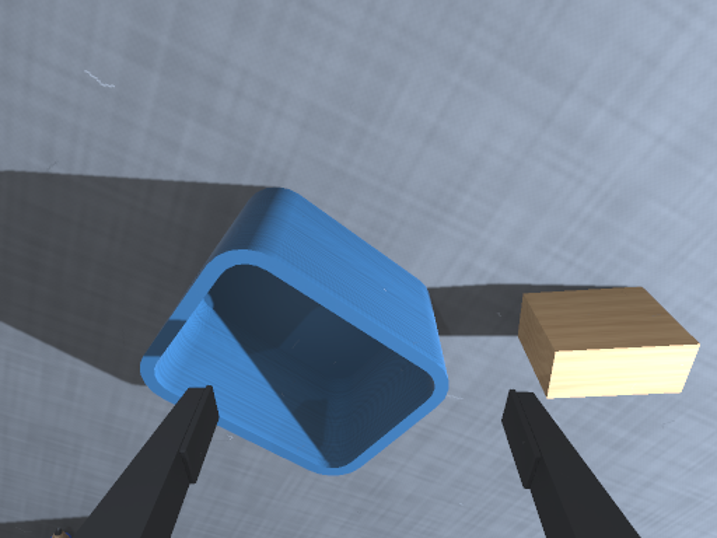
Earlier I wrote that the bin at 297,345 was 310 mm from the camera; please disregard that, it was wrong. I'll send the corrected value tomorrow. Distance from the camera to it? 221 mm
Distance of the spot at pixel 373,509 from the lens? 296 mm
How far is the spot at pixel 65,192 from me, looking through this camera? 185 mm
